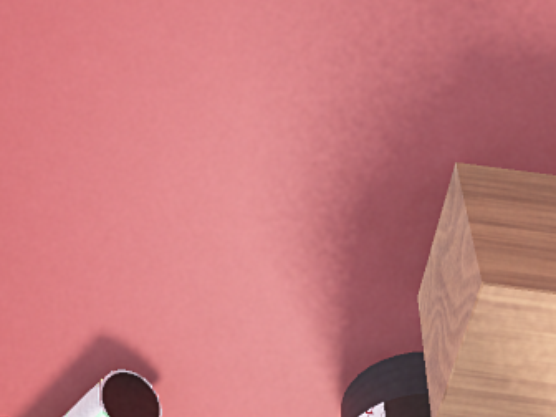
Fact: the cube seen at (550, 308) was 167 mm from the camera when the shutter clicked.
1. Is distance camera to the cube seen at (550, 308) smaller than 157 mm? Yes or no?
no
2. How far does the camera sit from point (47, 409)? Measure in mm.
270
